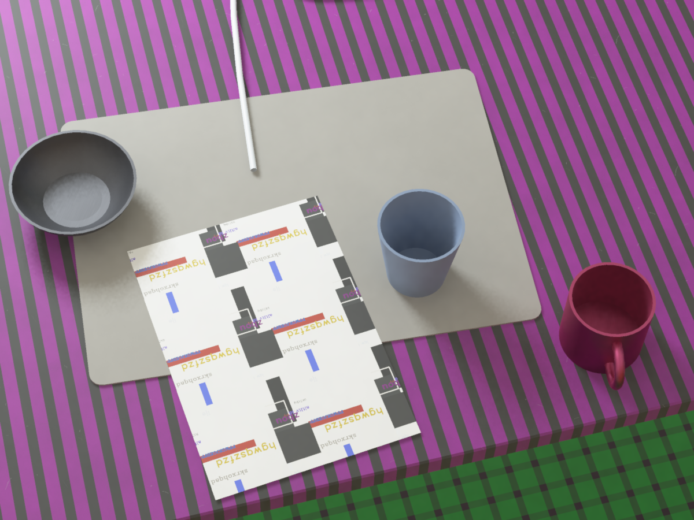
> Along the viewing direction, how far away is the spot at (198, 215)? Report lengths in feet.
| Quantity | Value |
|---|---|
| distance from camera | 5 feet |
5 feet
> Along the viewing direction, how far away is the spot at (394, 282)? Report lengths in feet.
5 feet
